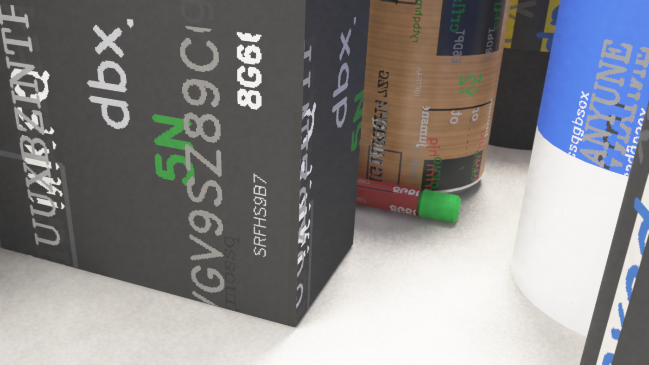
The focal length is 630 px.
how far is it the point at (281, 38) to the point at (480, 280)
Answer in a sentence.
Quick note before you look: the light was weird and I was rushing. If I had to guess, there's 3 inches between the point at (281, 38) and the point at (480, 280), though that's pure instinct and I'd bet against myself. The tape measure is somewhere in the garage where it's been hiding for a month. The 3D distance between the point at (281, 38) and the point at (480, 280) comes to 3.4 inches.
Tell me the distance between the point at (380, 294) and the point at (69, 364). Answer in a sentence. Measured in 3D, the distance from the point at (380, 294) to the point at (69, 364) is 2.8 inches.
